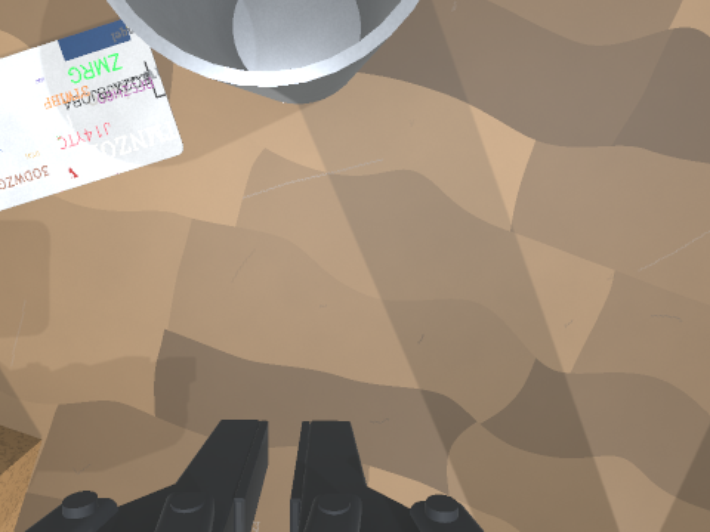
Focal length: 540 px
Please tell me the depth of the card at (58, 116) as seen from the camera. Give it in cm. 20.6 cm
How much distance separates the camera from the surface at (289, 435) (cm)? 22.8 cm
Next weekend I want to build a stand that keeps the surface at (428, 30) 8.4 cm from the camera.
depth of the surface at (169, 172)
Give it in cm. 21.1 cm
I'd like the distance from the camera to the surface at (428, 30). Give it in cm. 20.7 cm
